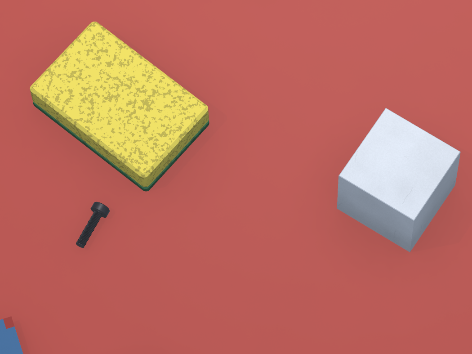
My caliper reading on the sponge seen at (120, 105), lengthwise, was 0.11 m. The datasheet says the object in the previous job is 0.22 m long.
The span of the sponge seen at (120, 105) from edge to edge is 0.07 m.
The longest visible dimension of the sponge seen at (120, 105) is 0.11 m.
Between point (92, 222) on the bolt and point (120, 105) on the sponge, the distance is 0.08 m.
